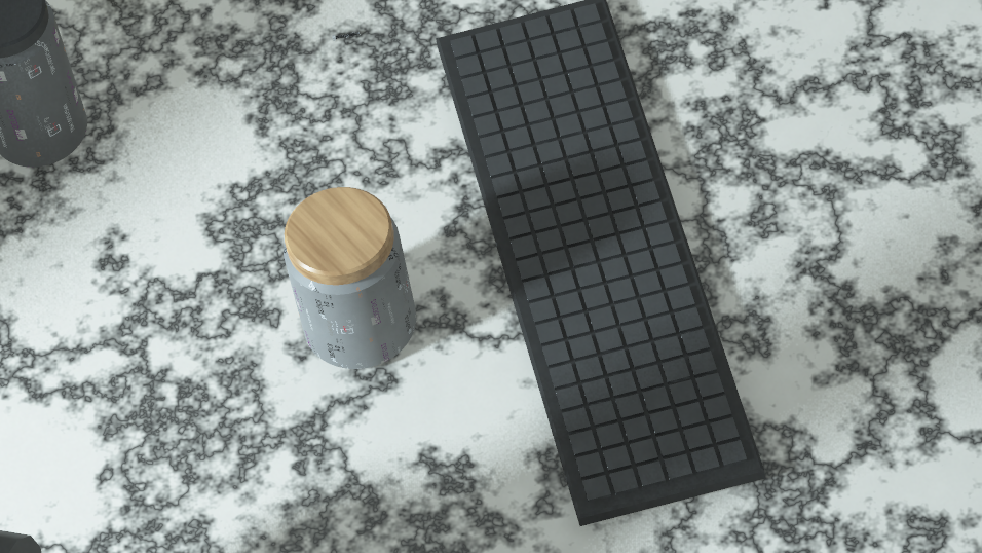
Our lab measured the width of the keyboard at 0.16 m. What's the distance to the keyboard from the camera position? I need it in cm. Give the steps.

Real size = 16.0 cm (from the question)
Opposite edges: (509, 285), (684, 233)
Size in pixels = sqrt((684 - 509)^2 + (285 - 233)^2) = 183 px
Focal length: about 3650 px
Depth = focal length * real size / size in pixels = 3650 * 16.0 / 183 = 319.1 cm
